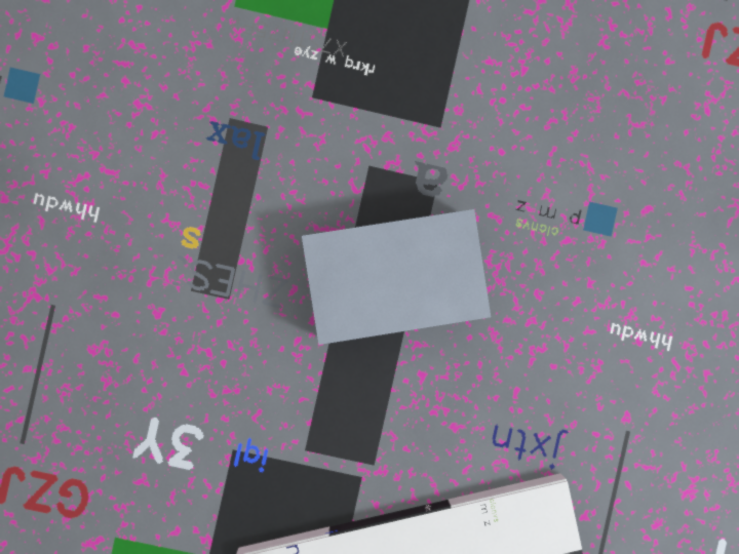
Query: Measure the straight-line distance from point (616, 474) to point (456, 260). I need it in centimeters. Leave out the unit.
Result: 14.9
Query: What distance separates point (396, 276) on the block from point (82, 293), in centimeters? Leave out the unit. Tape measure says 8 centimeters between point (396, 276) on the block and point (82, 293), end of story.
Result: 8
